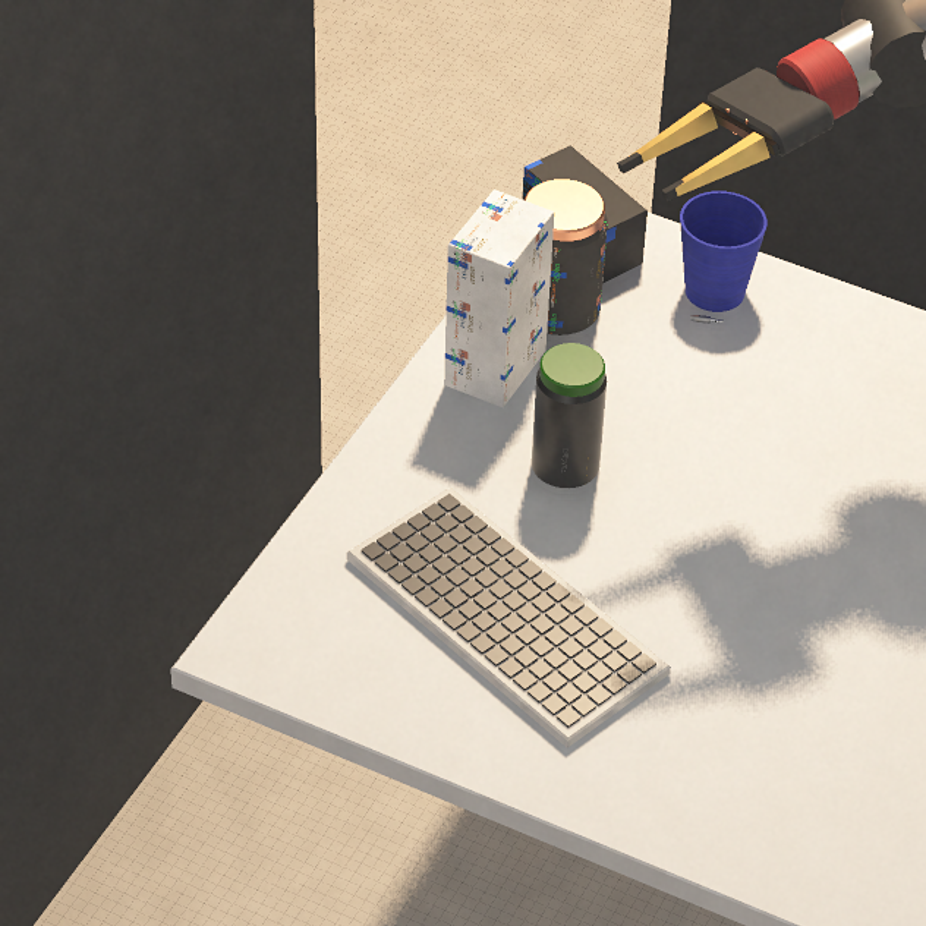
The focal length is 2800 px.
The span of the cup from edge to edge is 8 cm.
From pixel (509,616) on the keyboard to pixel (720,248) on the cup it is 48 cm.
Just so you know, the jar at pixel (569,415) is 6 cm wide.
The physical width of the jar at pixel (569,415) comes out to 6 cm.
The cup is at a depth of 267 cm.
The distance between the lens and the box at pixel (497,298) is 253 cm.
